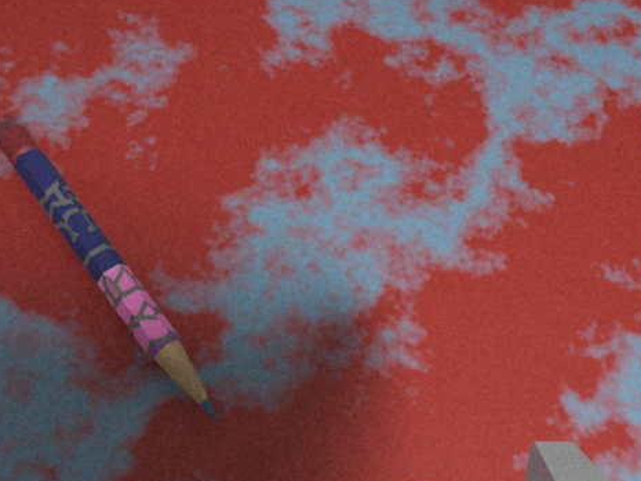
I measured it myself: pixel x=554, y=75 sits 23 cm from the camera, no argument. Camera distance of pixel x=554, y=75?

23 cm

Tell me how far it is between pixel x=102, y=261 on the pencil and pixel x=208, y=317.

2.8 cm

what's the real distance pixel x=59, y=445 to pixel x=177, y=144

8.3 cm

